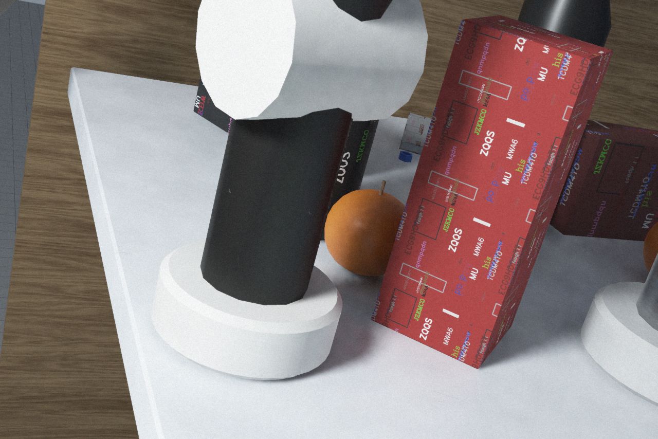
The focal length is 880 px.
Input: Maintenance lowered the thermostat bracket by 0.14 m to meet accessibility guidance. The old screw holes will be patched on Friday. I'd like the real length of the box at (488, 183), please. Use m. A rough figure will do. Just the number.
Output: 0.2
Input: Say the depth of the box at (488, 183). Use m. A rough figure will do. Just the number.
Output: 0.5
